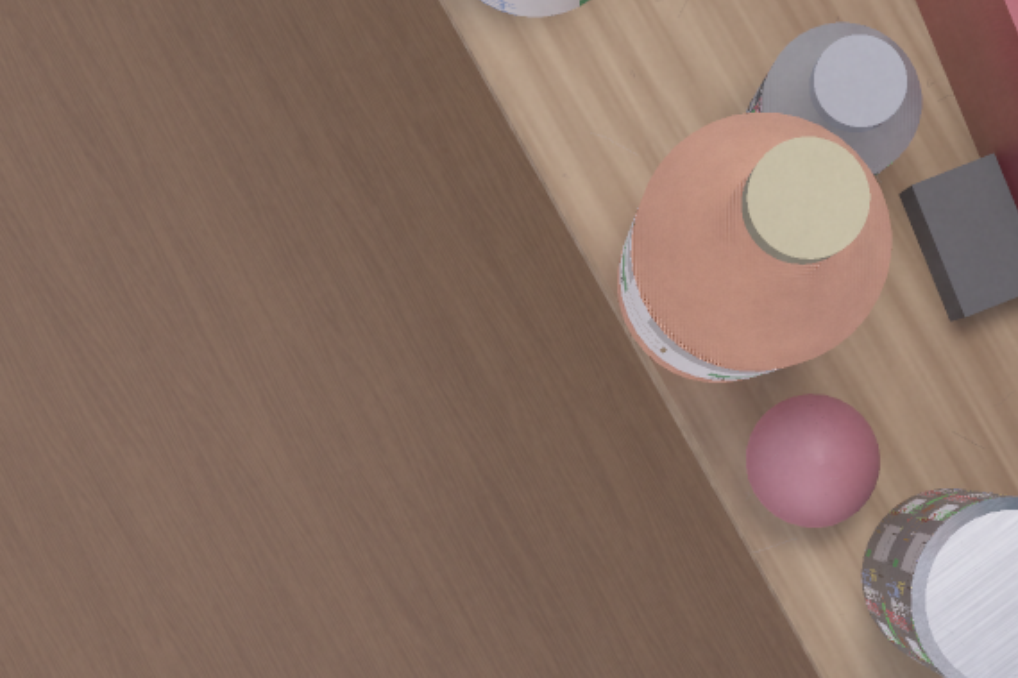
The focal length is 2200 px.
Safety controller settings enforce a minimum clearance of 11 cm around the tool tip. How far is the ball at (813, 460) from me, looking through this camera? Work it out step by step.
Physical size ≈ 4.7 cm
Edge pixels: (746, 460), (879, 460)
Size in pixels = 879 − 746 = 133 px
Depth = focal length × physical size / size in pixels = 2200 × 4.7 / 133 = 77.7 cm
